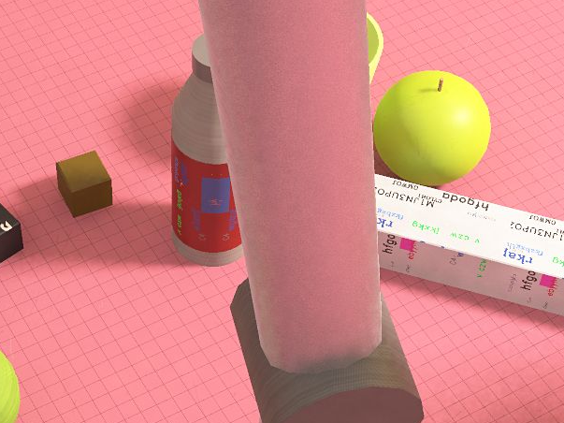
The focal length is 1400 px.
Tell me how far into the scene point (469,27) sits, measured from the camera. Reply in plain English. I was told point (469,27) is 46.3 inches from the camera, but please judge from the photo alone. Somewhere near 42 inches.
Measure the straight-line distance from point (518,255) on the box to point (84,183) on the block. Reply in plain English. About 11 inches, straight-line.
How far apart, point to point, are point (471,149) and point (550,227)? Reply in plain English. ~2.9 inches
